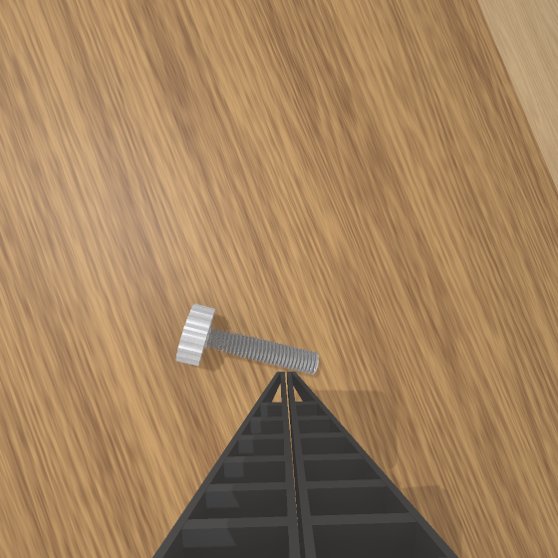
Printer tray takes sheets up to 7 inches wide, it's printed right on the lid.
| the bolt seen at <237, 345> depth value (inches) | 6 |
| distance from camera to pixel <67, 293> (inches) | 6 |
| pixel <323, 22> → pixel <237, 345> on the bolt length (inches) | 8 |
